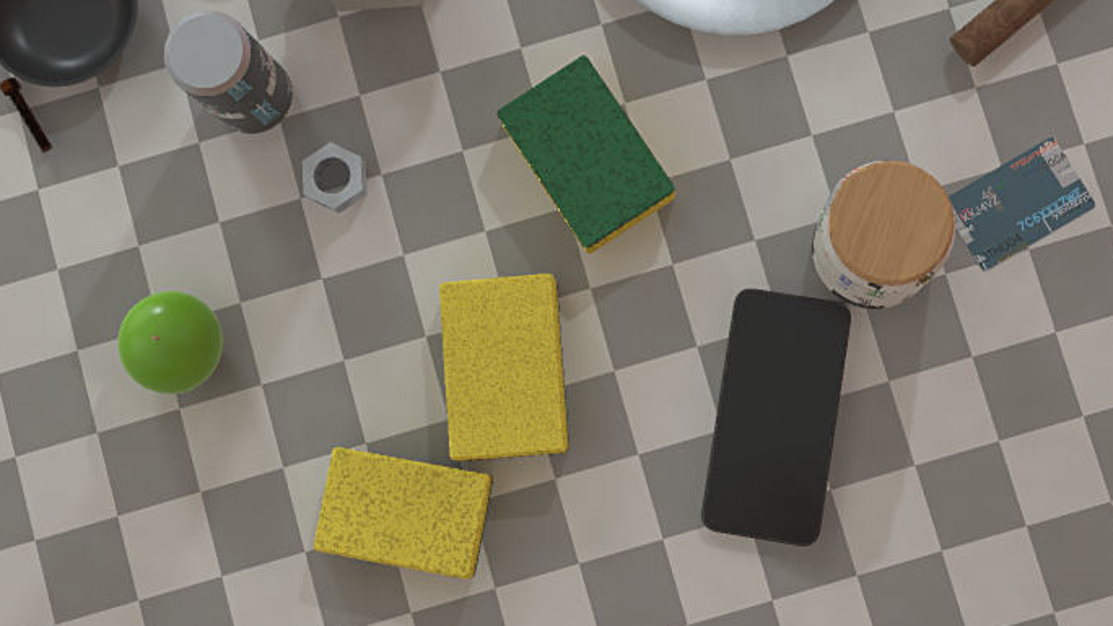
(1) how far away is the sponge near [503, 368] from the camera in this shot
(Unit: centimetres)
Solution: 126.3 centimeters, roughly.
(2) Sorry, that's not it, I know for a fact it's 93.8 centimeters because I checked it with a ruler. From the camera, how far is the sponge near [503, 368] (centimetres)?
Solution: It's 93.8 centimeters away.
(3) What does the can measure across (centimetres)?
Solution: 3.7 centimeters
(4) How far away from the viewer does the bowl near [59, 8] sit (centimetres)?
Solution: 99.7 centimeters.
